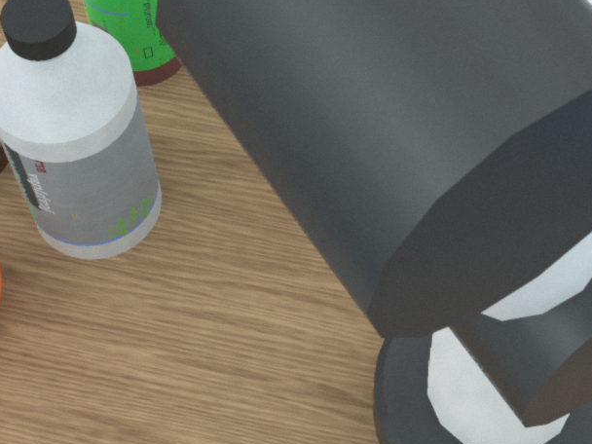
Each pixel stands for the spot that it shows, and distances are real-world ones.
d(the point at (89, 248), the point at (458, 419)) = 21.3 cm.
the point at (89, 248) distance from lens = 66.3 cm.
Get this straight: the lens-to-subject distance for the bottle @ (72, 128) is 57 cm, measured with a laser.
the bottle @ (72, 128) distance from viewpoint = 57 cm.
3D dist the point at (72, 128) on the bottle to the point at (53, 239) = 10.7 cm.
